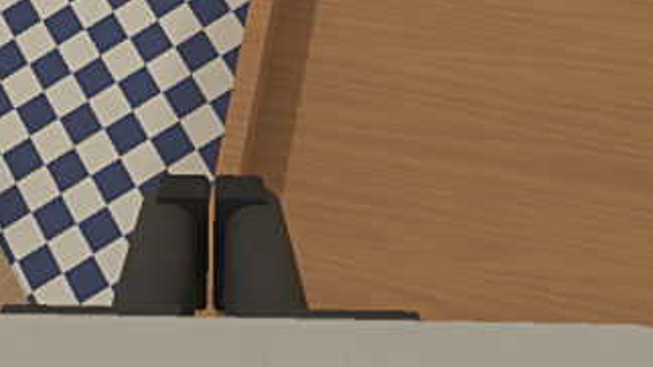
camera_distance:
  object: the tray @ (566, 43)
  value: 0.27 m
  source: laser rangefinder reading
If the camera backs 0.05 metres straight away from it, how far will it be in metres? 0.32 metres
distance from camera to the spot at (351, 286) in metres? 0.258 metres
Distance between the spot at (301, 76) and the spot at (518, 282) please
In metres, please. 0.099 metres
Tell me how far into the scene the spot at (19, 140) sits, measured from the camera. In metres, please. 0.268 metres
